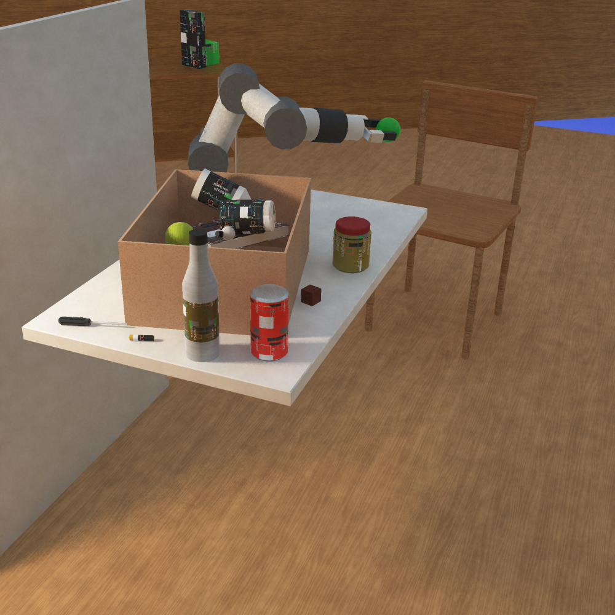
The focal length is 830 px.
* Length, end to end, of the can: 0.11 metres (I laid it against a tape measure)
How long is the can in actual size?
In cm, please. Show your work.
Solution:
Physical size ≈ 11.0 cm (from the question)
So the length is 11.0 cm.
